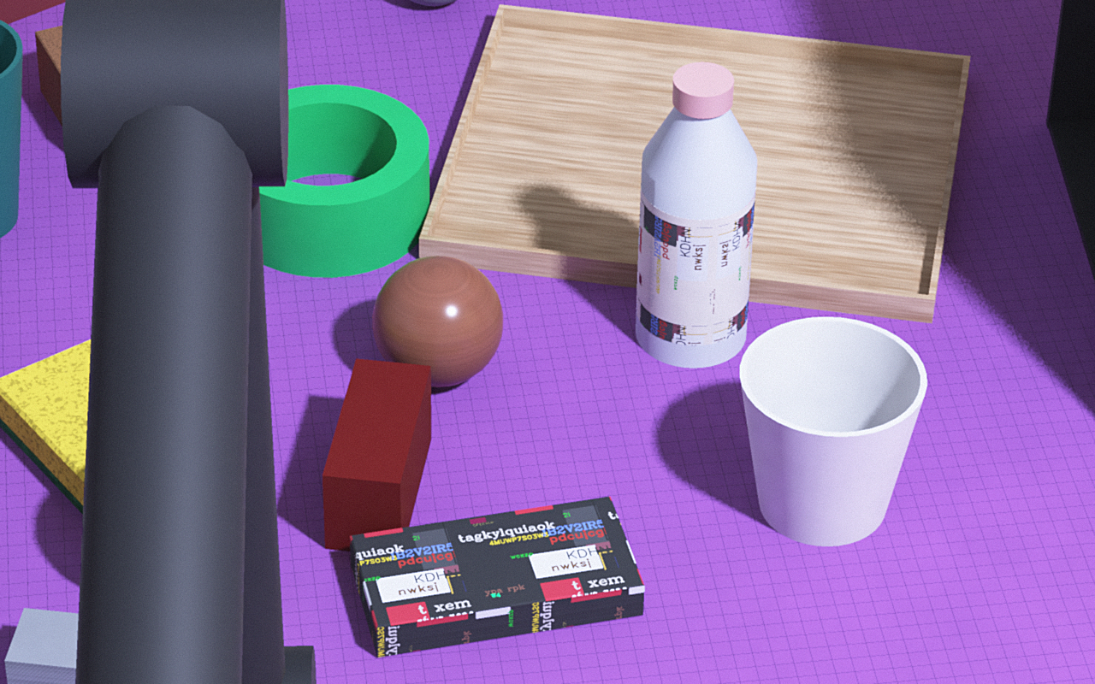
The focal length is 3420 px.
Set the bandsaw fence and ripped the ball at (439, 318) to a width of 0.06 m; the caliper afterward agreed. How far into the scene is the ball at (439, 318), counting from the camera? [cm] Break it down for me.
Real size ≈ 6.0 cm (your figure)
Opposite edges: (381, 287), (496, 350)
Size in the image = √((496 - 381)² + (350 - 287)²) = 131 px
Depth = focal length × real size / size in the image = 3420 × 6.0 / 131 = 156.6 cm
